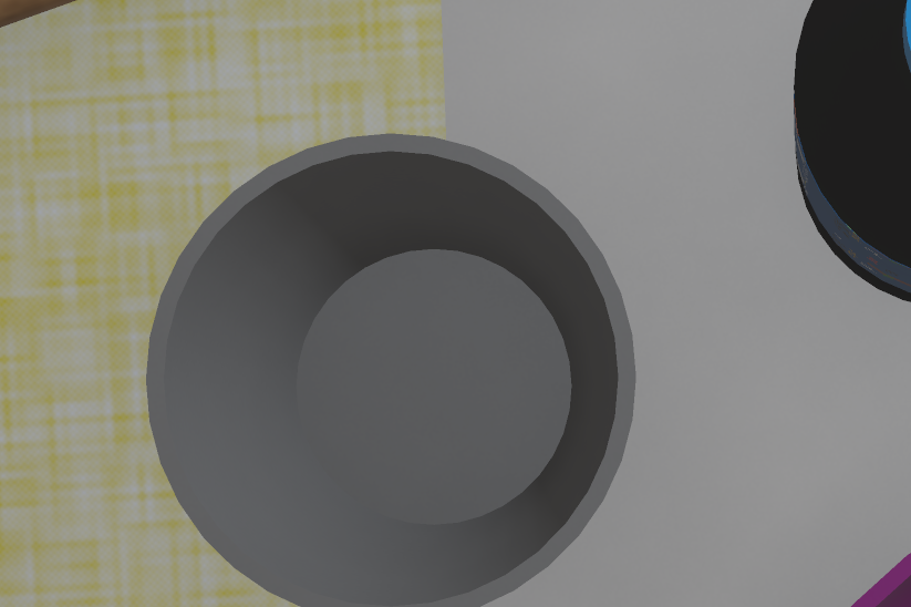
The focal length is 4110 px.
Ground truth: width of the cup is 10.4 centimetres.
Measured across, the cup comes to 10.4 centimetres.
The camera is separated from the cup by 97.6 centimetres.
